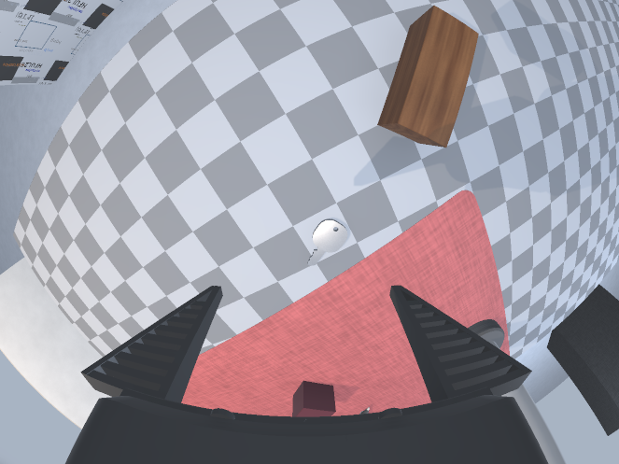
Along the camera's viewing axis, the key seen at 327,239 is 198 mm out.
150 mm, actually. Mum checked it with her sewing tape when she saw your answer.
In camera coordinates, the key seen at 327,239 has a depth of 150 mm.
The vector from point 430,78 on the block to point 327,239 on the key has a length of 105 mm.
